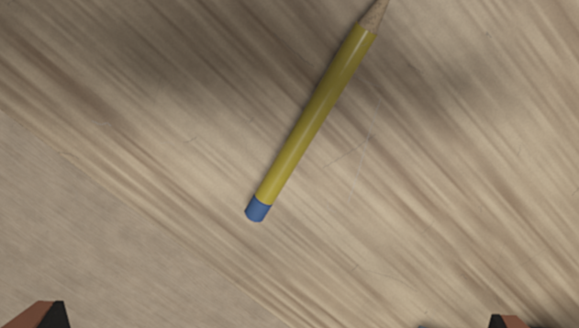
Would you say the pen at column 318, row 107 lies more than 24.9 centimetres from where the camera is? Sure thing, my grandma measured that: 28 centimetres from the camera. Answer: yep
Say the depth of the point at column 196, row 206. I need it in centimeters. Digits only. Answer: 33.2
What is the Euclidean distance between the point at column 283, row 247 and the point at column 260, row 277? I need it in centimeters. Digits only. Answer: 3.4
